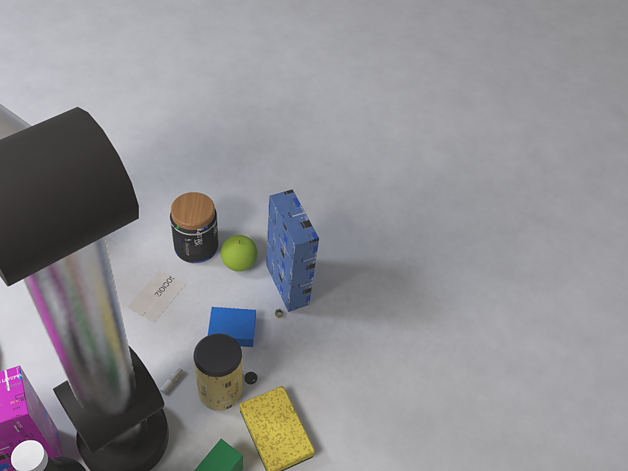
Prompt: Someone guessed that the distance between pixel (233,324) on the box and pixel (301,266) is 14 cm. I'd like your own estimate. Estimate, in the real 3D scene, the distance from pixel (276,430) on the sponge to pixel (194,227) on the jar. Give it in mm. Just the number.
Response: 339

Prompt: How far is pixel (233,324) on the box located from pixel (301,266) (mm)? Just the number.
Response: 148

